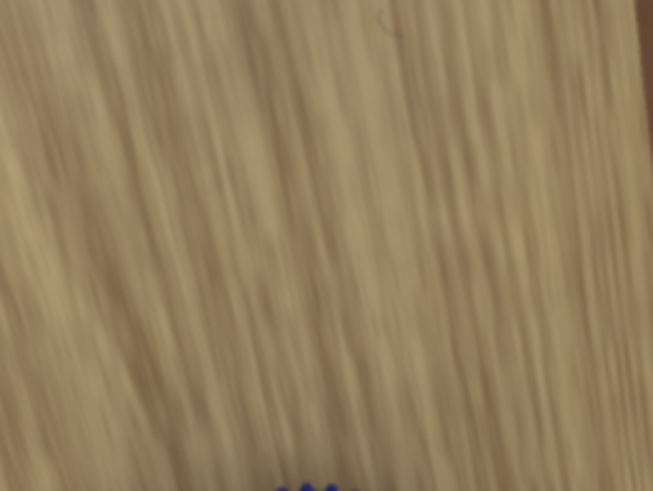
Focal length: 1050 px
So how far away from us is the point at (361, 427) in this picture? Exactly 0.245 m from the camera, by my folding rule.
0.245 m
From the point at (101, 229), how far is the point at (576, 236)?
Roughly 0.101 m
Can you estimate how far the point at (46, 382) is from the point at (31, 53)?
Roughly 0.074 m
